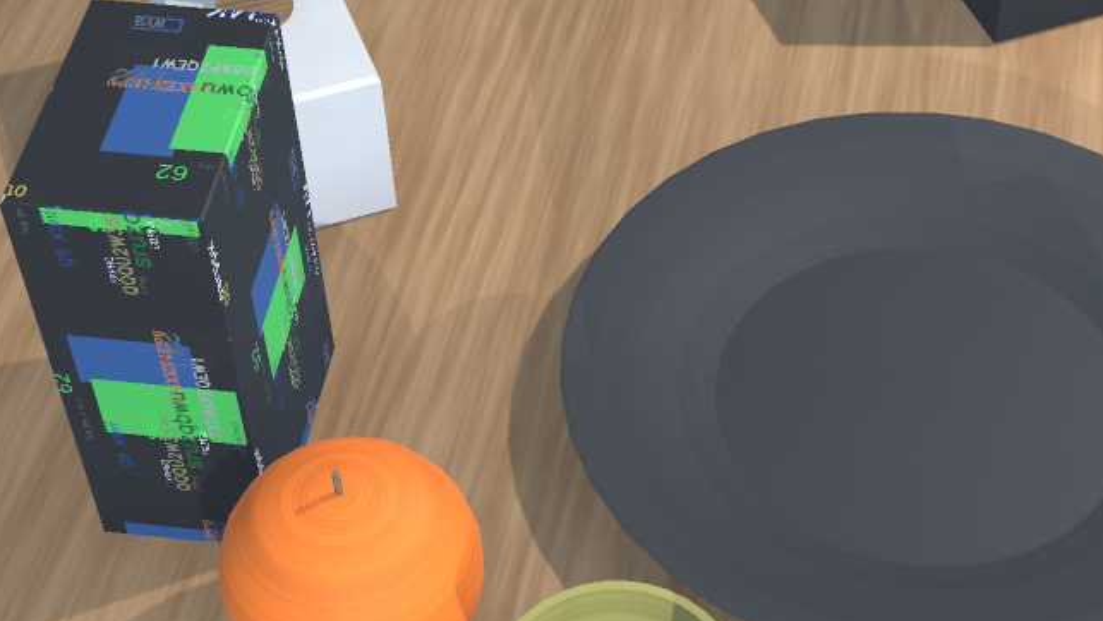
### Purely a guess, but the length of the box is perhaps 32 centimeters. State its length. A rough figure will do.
approximately 18 centimeters

